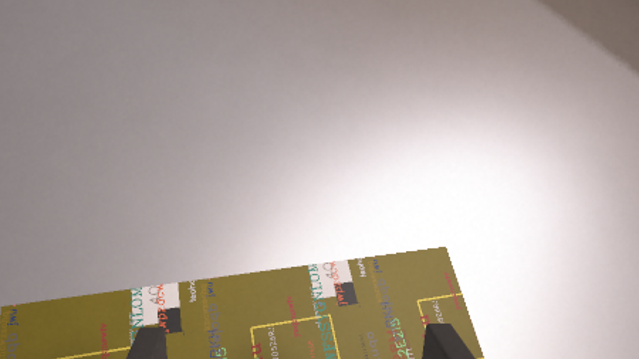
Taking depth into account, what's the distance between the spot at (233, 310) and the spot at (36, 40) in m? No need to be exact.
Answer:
0.2 metres
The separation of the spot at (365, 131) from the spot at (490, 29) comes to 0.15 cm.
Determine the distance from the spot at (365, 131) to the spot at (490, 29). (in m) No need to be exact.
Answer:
I think there's been a mix-up: it looks like 0.15 metres, not 0.15 cm.
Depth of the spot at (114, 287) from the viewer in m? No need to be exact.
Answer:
0.19 metres
